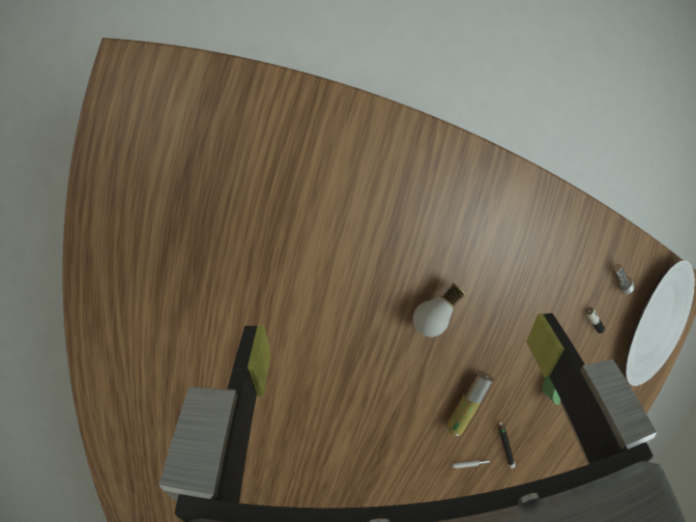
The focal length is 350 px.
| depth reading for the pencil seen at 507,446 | 329 mm |
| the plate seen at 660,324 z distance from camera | 355 mm |
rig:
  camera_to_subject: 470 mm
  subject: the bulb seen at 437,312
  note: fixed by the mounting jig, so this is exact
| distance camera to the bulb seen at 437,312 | 470 mm |
